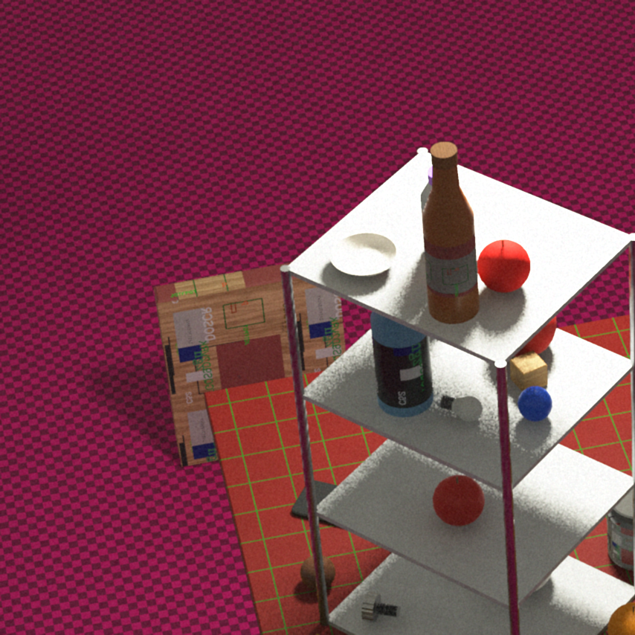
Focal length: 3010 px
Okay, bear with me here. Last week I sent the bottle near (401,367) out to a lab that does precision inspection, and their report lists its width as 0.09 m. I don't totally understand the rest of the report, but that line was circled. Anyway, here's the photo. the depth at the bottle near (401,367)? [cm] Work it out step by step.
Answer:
Real span = 9.0 cm (your figure)
Opposite edges: (374, 365), (431, 361)
Apparent span = sqrt((431 - 374)^2 + (365 - 361)^2) = 57 px
Depth = focal length * real span / apparent span = 3010 * 9.0 / 57 = 475.3 cm
